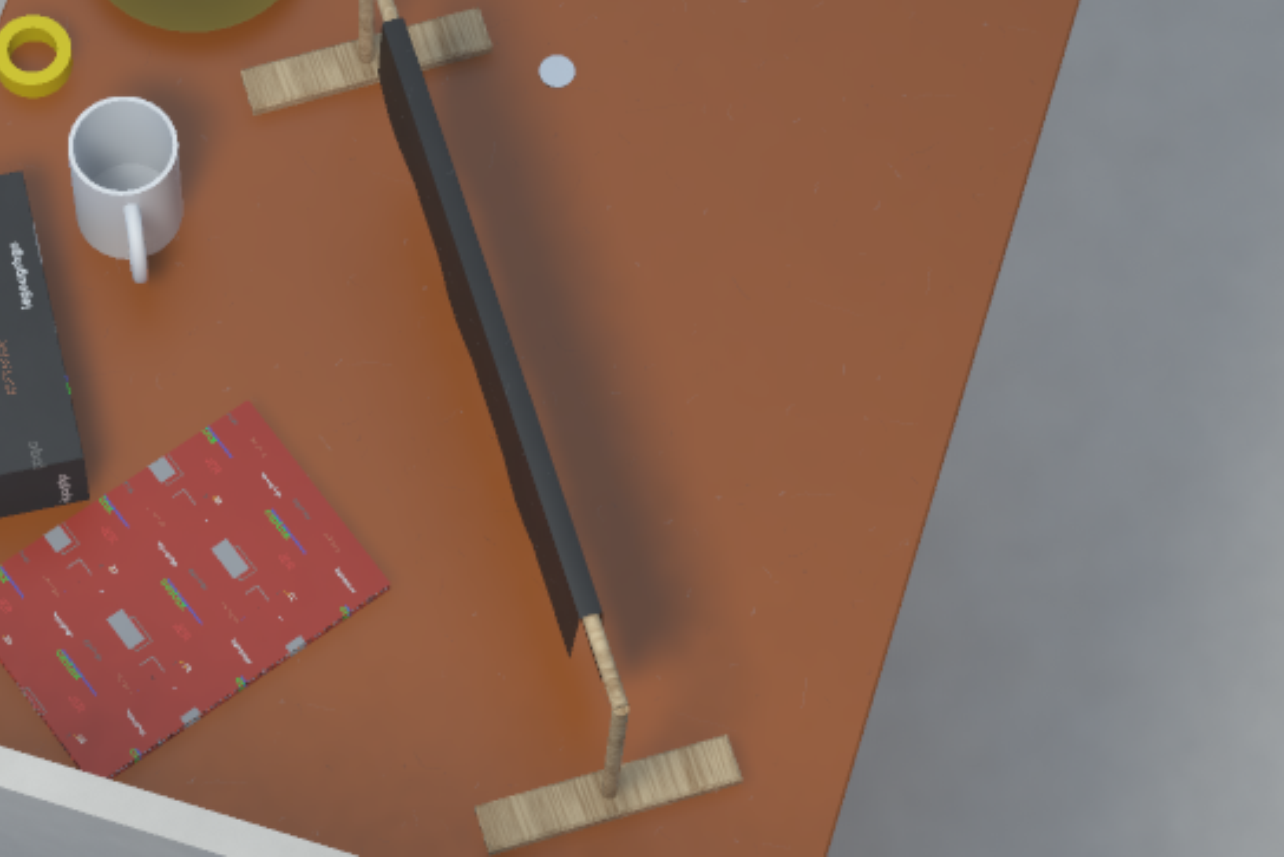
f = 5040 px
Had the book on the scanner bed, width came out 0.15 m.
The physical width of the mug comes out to 0.07 m.
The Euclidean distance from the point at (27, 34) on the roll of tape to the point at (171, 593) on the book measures 0.39 m.
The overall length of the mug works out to 0.11 m.
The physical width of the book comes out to 0.15 m.
